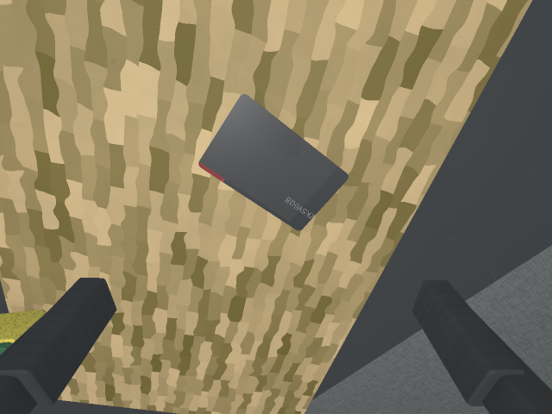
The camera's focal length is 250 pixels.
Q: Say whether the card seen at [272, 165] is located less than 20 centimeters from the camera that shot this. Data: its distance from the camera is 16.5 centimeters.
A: Yep.
